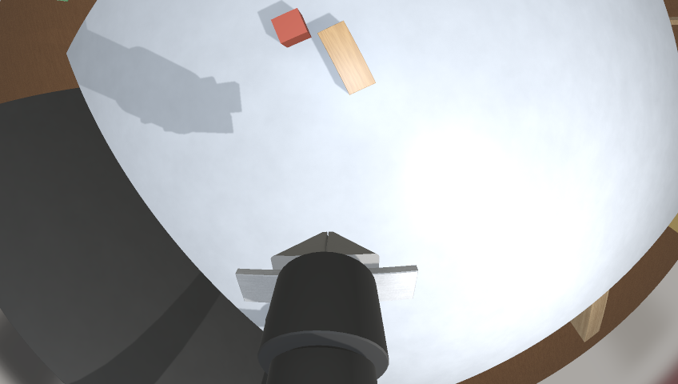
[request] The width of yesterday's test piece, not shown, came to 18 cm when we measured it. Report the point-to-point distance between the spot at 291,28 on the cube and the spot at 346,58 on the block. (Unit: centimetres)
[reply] Approx. 6.8 centimeters
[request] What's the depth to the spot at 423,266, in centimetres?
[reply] Approx. 37.6 centimeters
